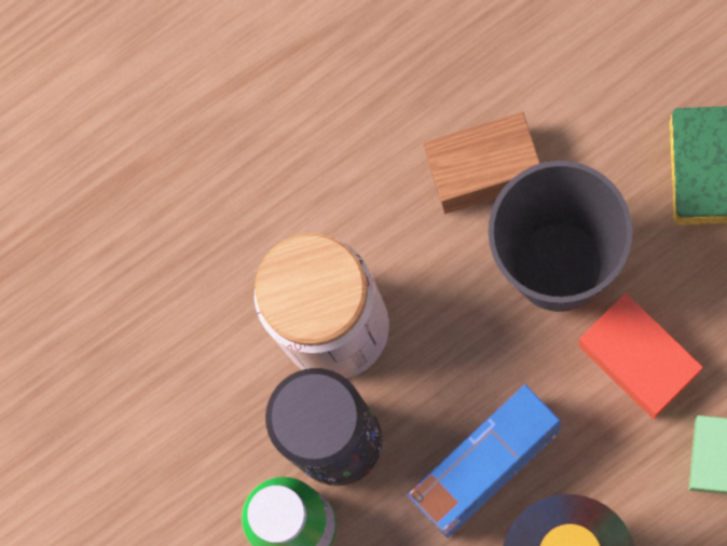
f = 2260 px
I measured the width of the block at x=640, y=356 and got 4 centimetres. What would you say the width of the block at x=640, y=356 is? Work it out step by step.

Real size ≈ 4.0 cm (as stated)
Answer: 4.0 cm
